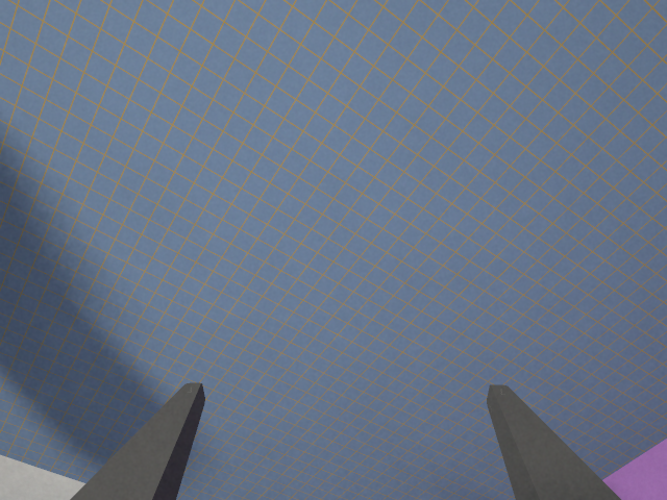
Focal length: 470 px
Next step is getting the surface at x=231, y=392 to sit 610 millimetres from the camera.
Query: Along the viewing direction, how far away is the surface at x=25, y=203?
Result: around 247 millimetres
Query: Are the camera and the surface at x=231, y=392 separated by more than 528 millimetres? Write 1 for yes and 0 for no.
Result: 0
